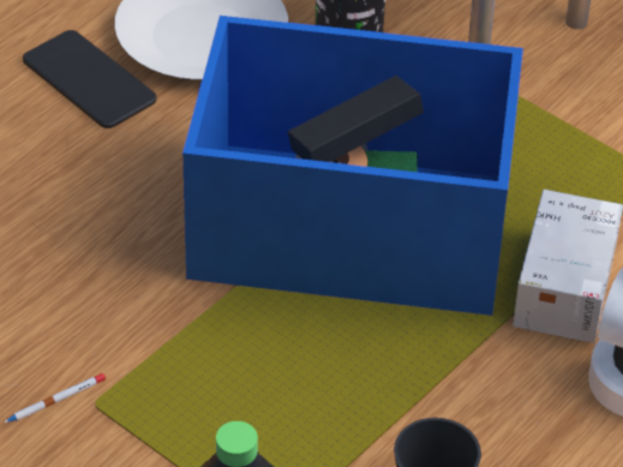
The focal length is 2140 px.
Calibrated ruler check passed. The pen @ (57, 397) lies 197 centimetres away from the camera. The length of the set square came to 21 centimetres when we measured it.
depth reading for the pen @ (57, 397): 197 centimetres.
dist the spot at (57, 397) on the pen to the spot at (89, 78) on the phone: 44 centimetres.
